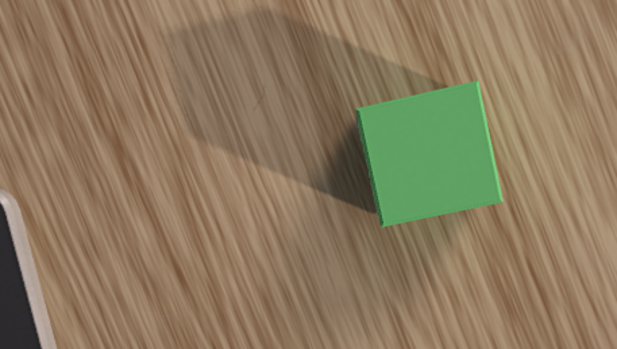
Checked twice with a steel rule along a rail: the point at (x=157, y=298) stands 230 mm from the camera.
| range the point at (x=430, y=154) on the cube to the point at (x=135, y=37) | 111 mm |
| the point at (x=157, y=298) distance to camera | 230 mm |
